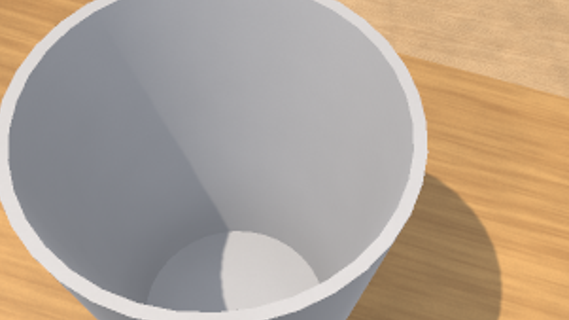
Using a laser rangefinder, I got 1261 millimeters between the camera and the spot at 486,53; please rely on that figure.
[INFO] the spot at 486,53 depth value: 1261 millimeters.
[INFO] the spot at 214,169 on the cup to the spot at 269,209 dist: 22 millimeters.
